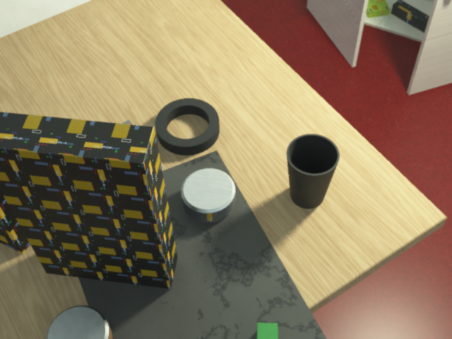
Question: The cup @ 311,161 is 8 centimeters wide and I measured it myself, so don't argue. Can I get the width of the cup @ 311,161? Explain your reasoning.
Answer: Real size ≈ 8.0 cm (as stated)
So the width is 8.0 cm.
